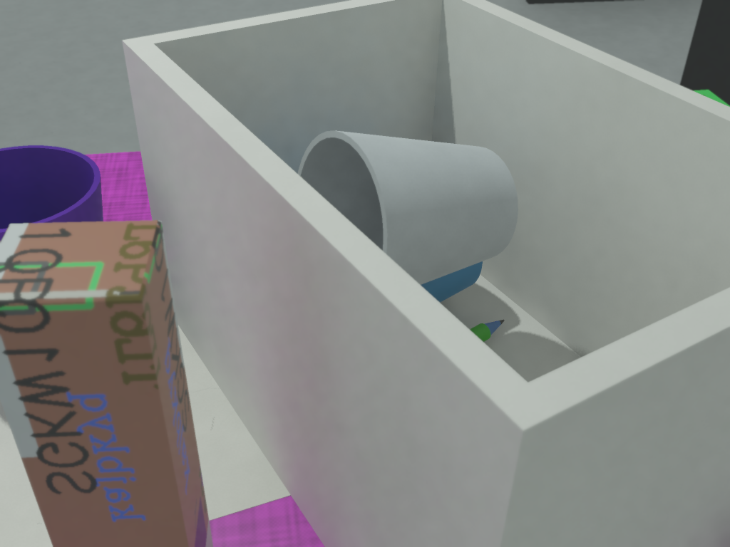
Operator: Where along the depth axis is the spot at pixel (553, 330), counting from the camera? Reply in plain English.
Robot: The depth at the spot at pixel (553, 330) is 47.3 cm.
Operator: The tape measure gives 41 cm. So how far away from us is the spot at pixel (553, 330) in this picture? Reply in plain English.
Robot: The depth of the spot at pixel (553, 330) is 41 cm.
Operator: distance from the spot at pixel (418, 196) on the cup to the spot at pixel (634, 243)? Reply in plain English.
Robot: The 3D distance between the spot at pixel (418, 196) on the cup and the spot at pixel (634, 243) comes to 10.9 cm.
